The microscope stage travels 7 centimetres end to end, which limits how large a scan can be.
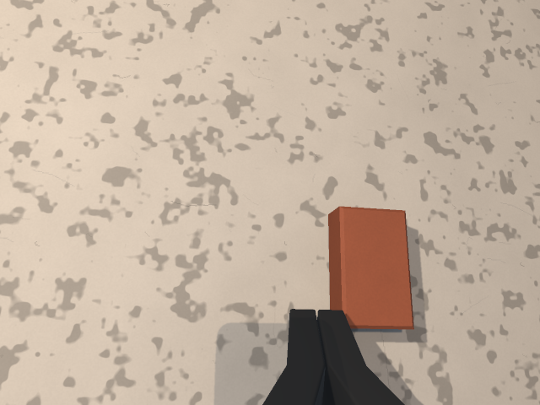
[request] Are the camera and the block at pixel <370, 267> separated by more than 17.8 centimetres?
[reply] no
